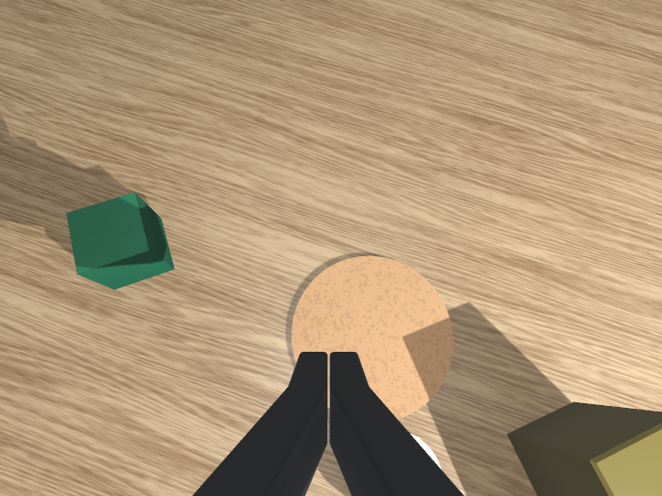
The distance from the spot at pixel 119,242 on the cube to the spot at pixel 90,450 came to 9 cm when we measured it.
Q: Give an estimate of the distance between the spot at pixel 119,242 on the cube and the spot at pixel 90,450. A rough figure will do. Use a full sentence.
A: As the crow flies, the spot at pixel 119,242 on the cube to the spot at pixel 90,450 is 9 cm.
